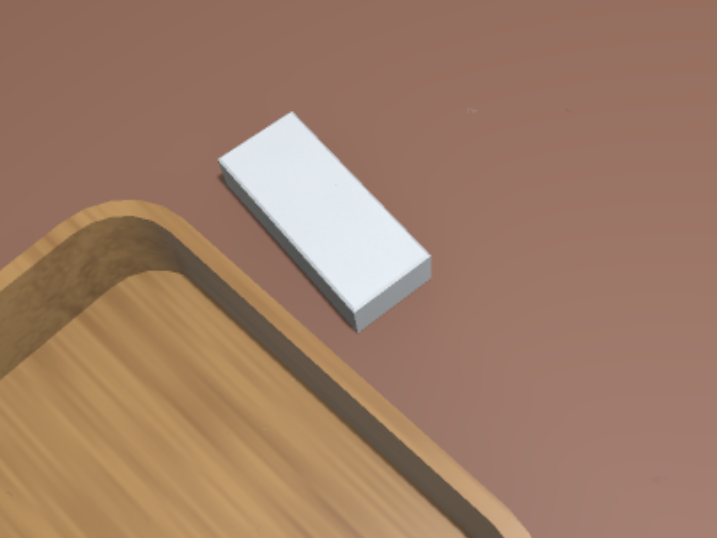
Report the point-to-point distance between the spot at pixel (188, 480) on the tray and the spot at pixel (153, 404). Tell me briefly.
Roughly 0.9 inches in a straight line.
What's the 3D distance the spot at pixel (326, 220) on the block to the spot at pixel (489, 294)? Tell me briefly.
Estimated: 2 inches.
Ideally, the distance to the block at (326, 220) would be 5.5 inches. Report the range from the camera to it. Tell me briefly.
9.8 inches or so.
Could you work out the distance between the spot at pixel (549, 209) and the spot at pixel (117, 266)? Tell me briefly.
About 5 inches.
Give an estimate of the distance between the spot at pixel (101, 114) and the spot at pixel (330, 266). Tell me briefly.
Roughly 4 inches.
